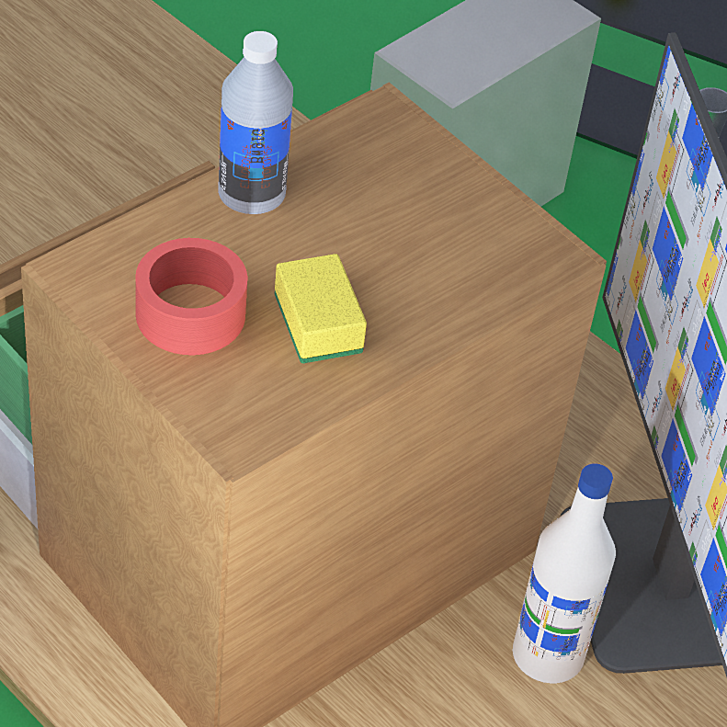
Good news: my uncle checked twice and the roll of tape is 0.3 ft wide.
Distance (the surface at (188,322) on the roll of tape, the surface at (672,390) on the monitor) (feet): 1.8
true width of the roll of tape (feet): 0.3
